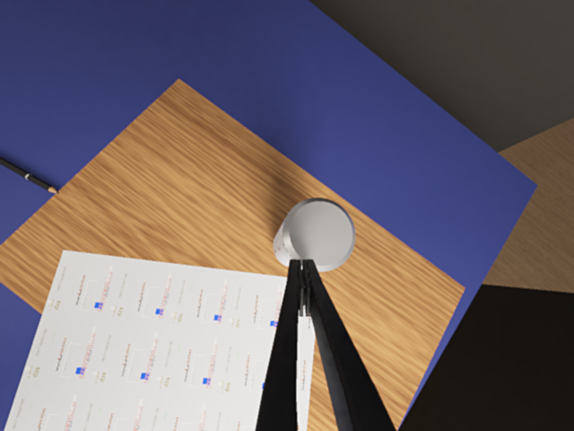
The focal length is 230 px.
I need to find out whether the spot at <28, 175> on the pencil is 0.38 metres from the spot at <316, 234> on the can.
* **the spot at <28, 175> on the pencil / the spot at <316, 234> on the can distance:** 0.34 metres.
